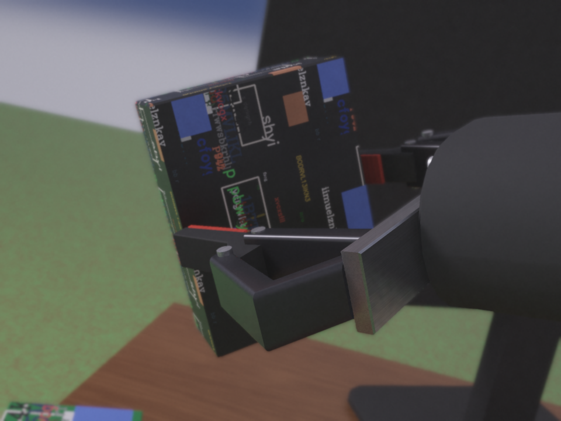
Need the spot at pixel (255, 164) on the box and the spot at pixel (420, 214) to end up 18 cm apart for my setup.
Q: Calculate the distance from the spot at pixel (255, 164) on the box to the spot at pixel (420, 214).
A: Approx. 8 cm.
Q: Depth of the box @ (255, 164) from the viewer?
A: Approx. 23.5 cm.
